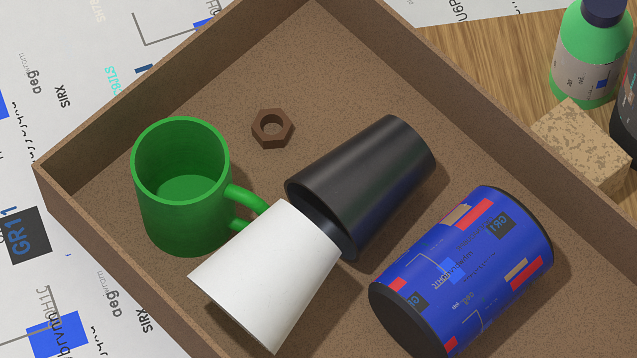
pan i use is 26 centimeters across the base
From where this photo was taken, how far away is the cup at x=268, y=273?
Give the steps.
Actual span: about 8.1 cm
Opposite edges: (230, 316), (313, 223)
Apparent span = sqrt((313 - 230)^2 + (316 - 223)^2) = 125 px
Focal length: about 1690 px
Depth = focal length * actual span / apparent span = 1690 * 8.1 / 125 = 109.5 cm
